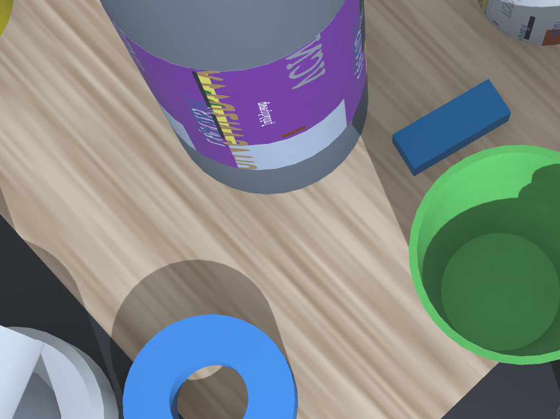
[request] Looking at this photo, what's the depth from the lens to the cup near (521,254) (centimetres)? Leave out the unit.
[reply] 52
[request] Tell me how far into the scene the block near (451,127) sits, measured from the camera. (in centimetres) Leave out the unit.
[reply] 53
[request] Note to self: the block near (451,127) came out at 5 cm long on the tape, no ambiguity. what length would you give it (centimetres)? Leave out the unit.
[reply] 5
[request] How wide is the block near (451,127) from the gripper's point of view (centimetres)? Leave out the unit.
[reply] 2
